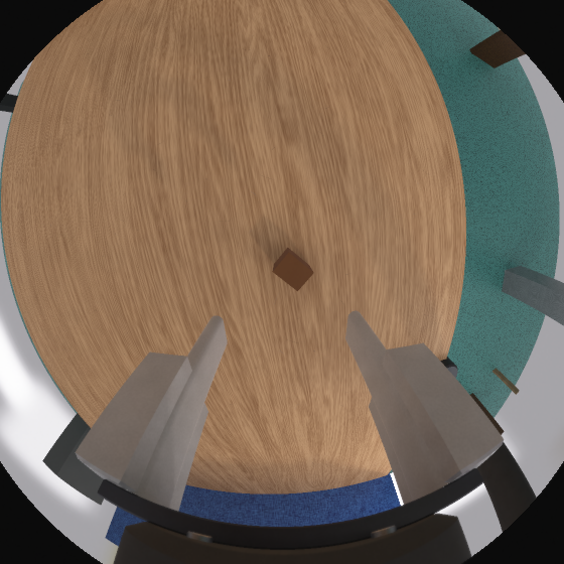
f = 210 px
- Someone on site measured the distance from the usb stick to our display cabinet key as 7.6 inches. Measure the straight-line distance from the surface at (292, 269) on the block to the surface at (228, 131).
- about 6.5 inches
